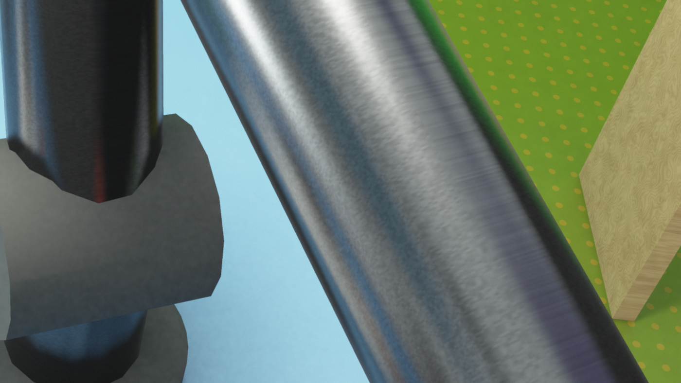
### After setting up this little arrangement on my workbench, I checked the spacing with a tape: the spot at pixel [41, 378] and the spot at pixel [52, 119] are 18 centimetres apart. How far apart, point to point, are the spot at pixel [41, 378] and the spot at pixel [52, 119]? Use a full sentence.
The 3D distance between the spot at pixel [41, 378] and the spot at pixel [52, 119] comes to 18 centimetres.

